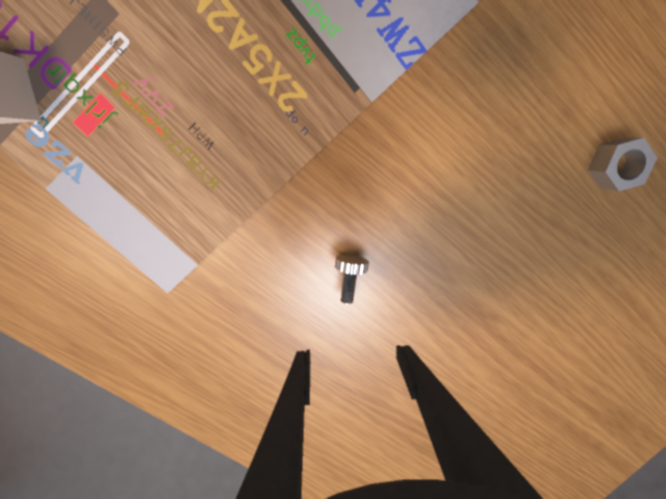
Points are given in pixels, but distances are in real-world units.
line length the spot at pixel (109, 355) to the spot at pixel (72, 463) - 1531 mm
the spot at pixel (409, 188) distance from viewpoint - 209 mm
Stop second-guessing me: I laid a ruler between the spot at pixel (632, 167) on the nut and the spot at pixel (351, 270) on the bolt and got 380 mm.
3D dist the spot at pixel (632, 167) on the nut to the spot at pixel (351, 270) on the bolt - 380 mm
